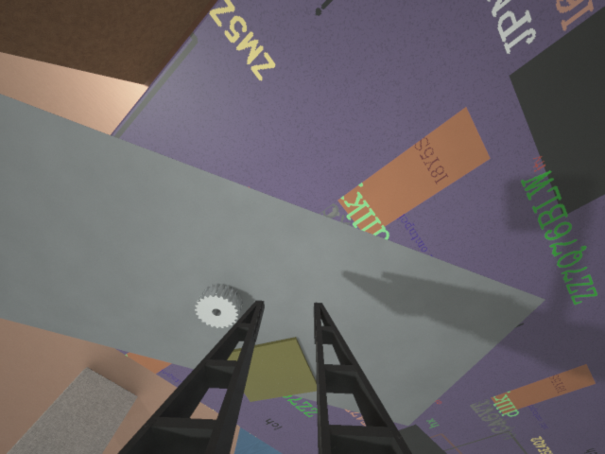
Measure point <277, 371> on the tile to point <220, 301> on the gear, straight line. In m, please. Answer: Approximately 0.134 metres
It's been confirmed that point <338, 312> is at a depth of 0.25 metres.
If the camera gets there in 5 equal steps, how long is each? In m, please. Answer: 0.05 metres
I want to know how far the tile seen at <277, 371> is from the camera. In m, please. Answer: Approximately 0.288 metres
